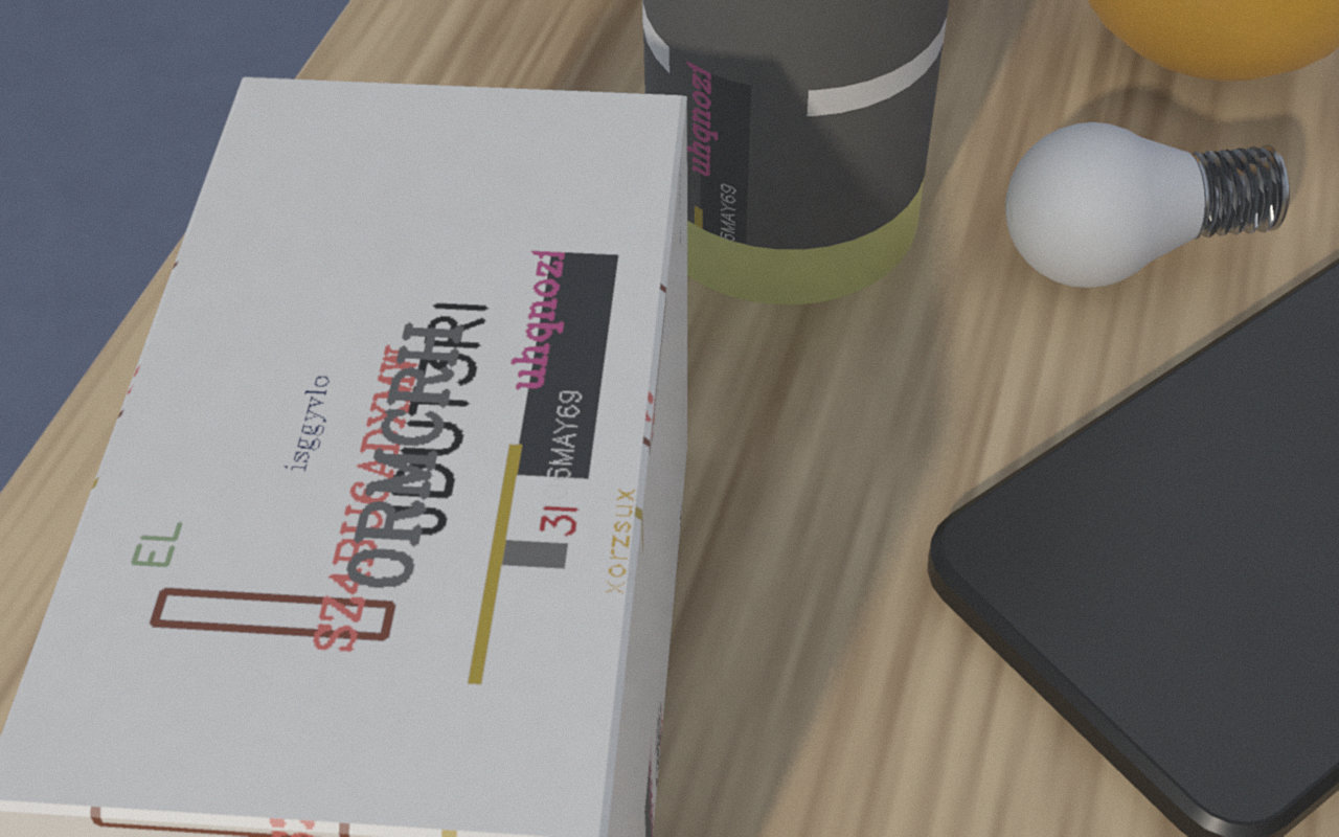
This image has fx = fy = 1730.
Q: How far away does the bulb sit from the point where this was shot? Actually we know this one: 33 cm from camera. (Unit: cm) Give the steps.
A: Distance from the camera = 33.0 cm (given)
No estimate is needed, so the answer is 33.0 cm.
